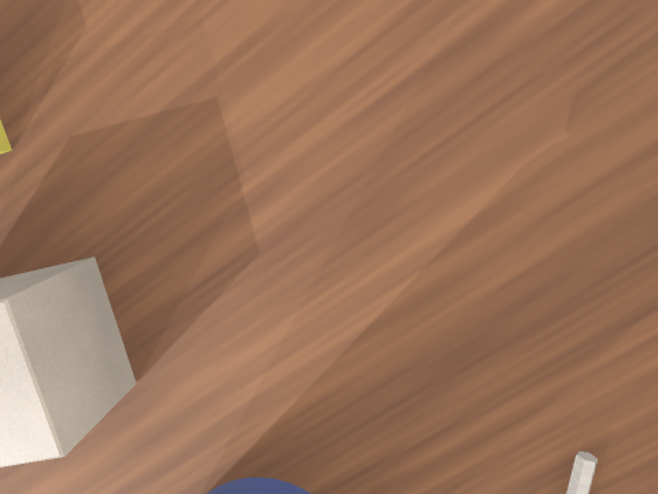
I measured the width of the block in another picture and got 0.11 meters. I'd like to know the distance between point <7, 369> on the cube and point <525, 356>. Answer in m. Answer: Measured in 3D, the distance from point <7, 369> on the cube to point <525, 356> is 0.128 meters.
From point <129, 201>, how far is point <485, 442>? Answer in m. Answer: Going straight from point <129, 201> to point <485, 442> covers 0.12 meters.
